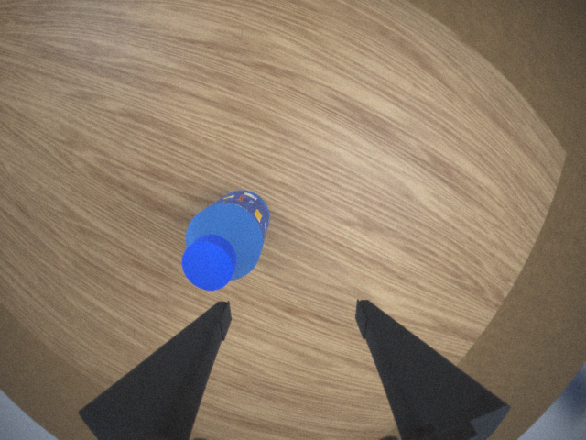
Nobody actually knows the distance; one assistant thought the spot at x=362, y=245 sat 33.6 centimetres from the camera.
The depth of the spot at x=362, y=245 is 26.7 centimetres.
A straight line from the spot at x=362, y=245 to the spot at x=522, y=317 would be 177.2 centimetres long.
